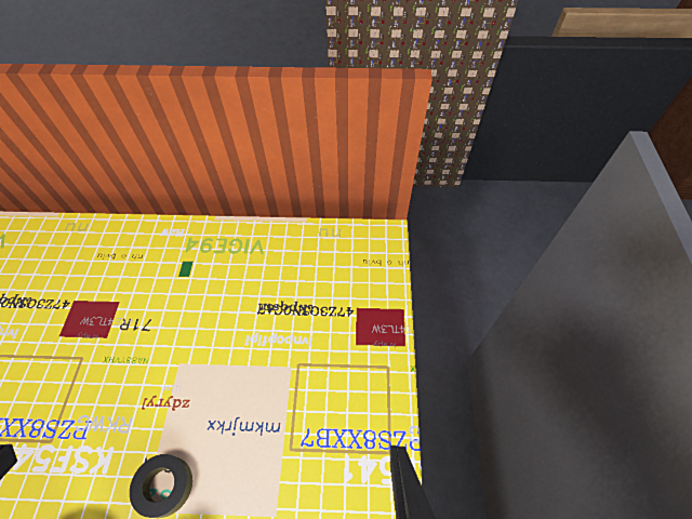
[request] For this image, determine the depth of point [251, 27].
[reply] Maybe 210.2 cm.
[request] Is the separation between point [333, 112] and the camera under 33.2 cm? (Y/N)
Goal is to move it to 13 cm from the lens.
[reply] N.
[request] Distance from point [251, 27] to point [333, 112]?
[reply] About 187.2 cm, straight-line.
